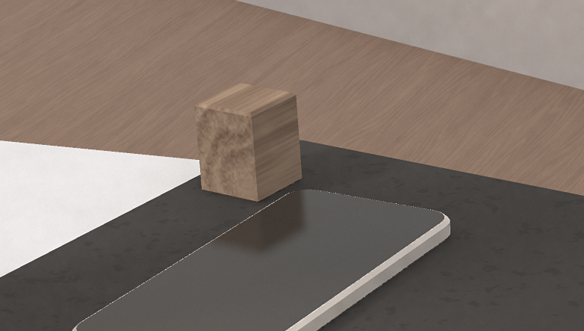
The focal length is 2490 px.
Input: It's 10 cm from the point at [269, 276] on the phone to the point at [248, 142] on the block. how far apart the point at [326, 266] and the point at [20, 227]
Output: 15 cm
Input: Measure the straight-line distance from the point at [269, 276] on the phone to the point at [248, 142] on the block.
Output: 10 cm
